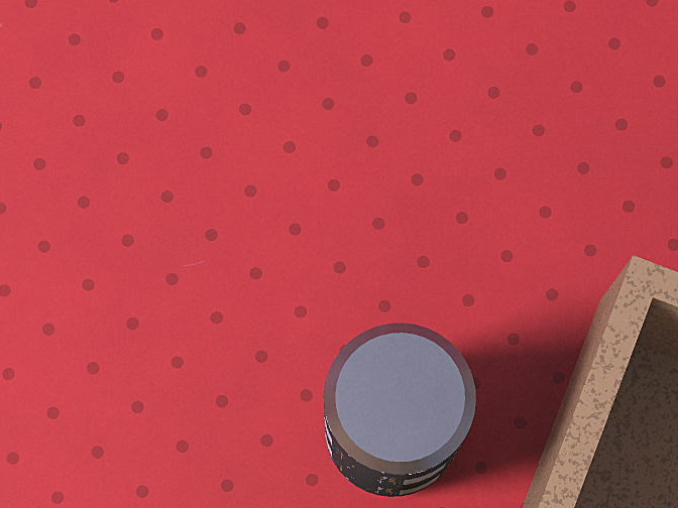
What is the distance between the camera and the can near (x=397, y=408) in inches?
Around 36.2 inches
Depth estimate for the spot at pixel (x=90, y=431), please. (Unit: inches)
Around 41.4 inches
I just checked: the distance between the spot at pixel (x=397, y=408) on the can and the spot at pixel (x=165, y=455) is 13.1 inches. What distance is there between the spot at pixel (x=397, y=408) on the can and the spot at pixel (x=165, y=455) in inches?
13.1 inches
